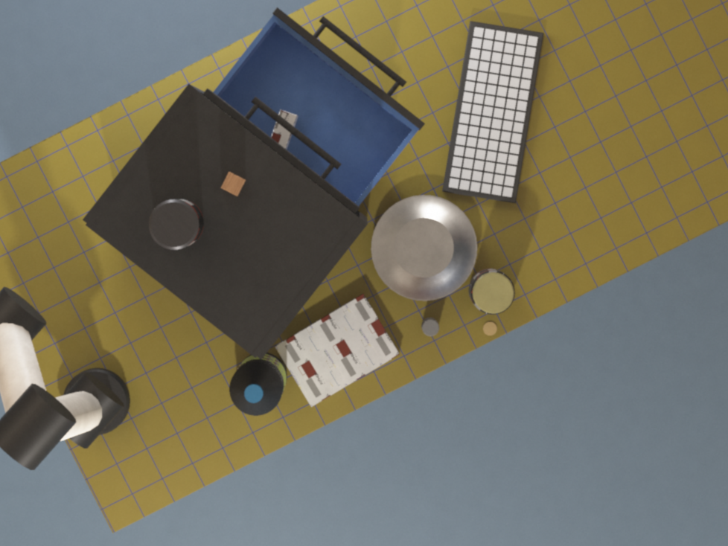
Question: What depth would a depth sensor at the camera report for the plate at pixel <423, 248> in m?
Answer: 4 m.

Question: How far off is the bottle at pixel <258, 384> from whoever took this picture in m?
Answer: 3.72 m.

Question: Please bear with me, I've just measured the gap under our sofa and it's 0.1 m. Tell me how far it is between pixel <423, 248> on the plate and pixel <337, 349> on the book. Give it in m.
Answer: 0.23 m.

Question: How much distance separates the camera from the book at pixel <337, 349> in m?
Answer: 3.99 m.

